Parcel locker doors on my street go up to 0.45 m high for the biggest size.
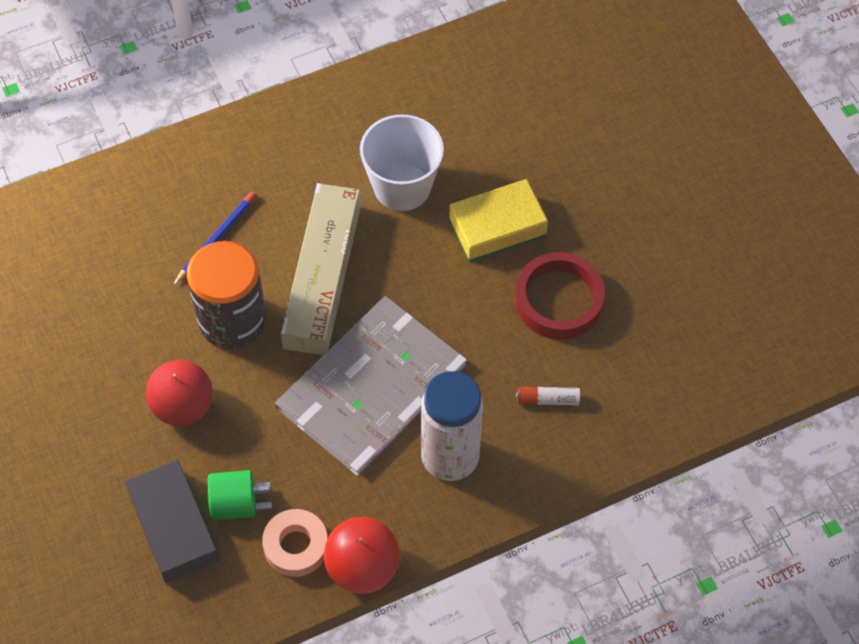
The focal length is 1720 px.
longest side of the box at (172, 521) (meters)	0.11
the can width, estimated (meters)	0.07
